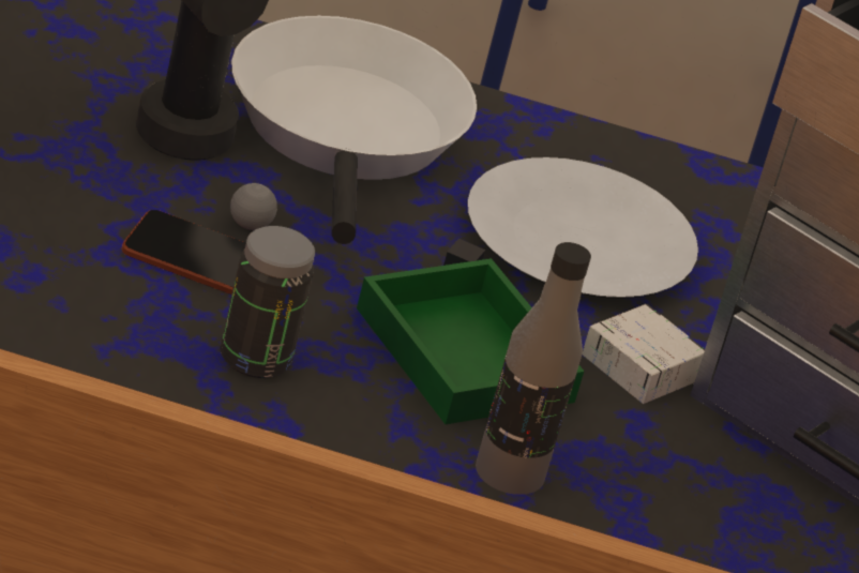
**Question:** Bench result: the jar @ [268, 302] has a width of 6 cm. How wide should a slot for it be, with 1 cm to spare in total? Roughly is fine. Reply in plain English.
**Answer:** It works out to 7 cm.

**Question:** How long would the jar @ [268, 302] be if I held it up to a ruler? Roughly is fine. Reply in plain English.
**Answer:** It's 13 cm long.

